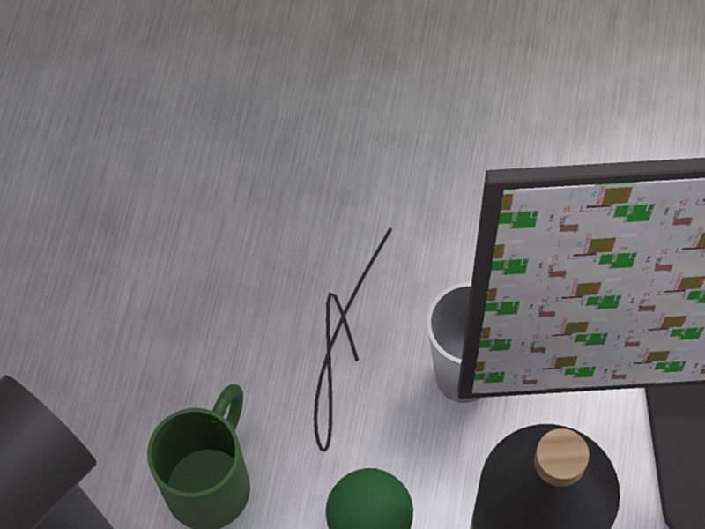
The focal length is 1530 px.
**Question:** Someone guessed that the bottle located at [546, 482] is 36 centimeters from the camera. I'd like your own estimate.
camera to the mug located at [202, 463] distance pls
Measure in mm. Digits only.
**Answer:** 1202

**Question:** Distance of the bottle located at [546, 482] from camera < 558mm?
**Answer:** no

